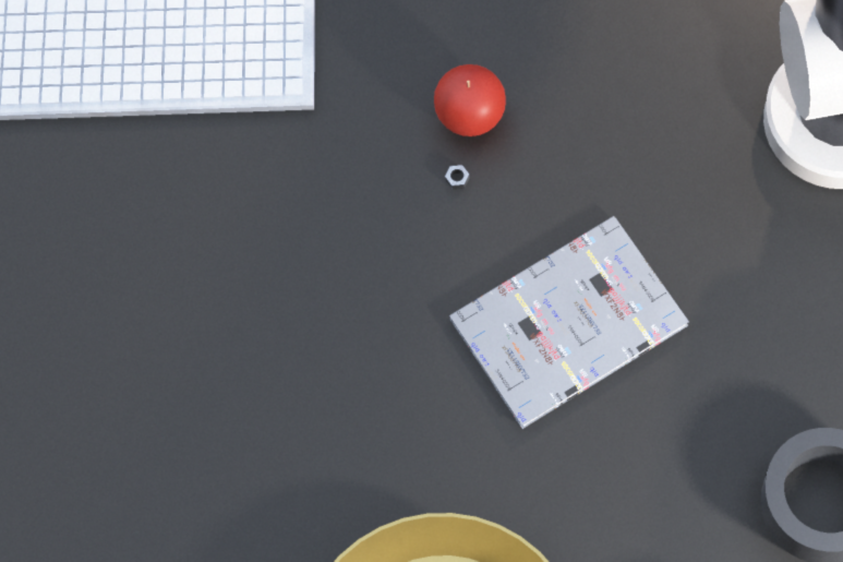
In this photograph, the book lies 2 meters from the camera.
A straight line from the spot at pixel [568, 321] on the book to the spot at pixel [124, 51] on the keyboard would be 0.5 meters long.
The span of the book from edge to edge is 0.12 meters.
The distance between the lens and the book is 2 meters.
